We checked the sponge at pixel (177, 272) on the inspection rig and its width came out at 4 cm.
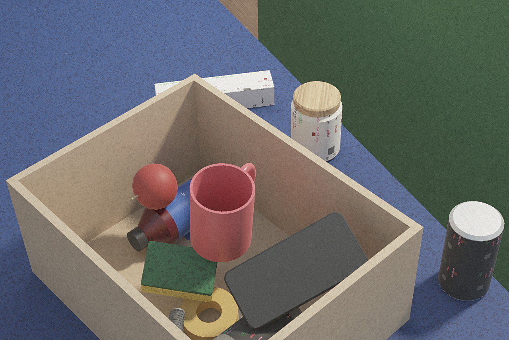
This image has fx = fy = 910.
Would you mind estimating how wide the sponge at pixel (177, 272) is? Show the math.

Real size = 4.0 cm, as given
So the width is 4.0 cm.
